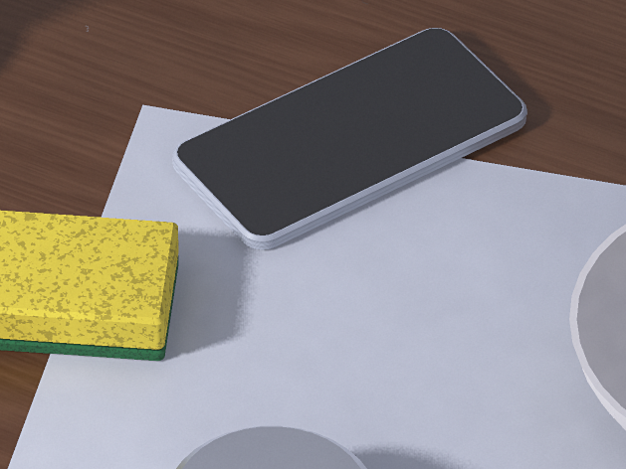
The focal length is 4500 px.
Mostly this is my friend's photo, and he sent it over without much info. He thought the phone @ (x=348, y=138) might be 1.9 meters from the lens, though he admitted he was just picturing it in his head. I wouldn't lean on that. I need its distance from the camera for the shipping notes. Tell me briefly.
The camera is separated from the phone @ (x=348, y=138) by 1.93 meters.
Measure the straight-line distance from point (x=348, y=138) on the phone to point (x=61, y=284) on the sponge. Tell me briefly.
Going straight from point (x=348, y=138) on the phone to point (x=61, y=284) on the sponge covers 0.16 meters.
